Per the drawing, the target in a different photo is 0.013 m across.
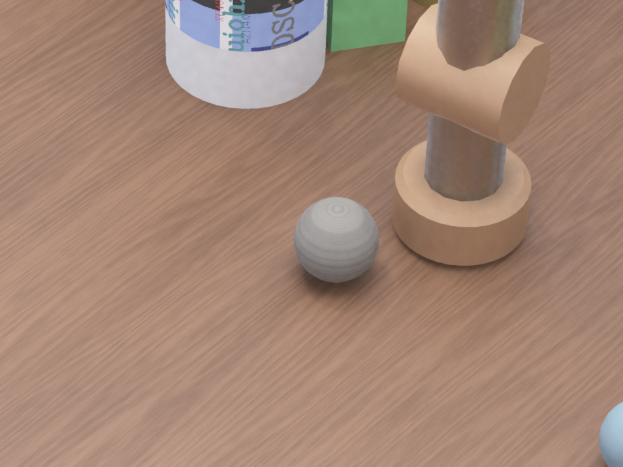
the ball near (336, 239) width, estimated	0.04 m.
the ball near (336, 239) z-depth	1.29 m.
